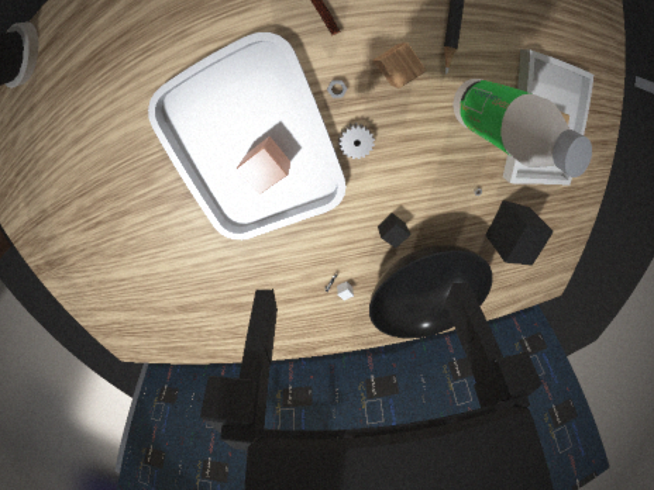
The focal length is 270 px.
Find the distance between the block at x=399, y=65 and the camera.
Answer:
approx. 18.8 cm
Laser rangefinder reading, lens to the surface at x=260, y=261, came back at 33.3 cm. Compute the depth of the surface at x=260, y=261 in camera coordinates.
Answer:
33.3 cm
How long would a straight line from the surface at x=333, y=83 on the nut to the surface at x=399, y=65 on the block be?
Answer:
approx. 5.8 cm
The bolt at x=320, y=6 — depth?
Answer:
approx. 15.8 cm
